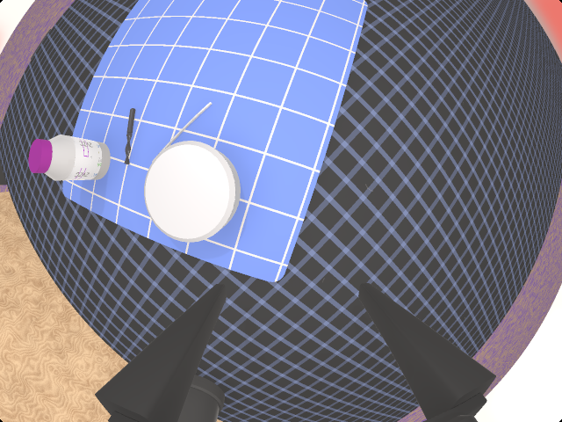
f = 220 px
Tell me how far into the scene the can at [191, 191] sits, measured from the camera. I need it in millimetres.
Looks like 163 mm.
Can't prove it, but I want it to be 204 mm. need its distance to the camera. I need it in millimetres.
Depth: 163 mm.
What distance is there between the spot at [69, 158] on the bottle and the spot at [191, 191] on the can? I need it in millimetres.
Estimated: 130 mm.
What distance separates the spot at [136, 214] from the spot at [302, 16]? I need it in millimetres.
288 mm
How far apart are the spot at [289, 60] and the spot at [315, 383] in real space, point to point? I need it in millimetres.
~400 mm
